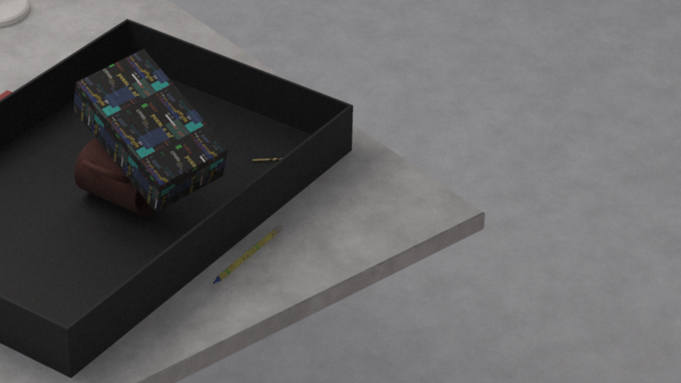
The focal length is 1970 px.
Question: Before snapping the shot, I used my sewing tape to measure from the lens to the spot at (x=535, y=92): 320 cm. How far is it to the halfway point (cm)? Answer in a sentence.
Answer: That would be 160 cm.

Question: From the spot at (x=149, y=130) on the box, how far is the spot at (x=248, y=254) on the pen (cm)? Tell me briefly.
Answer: 16 cm

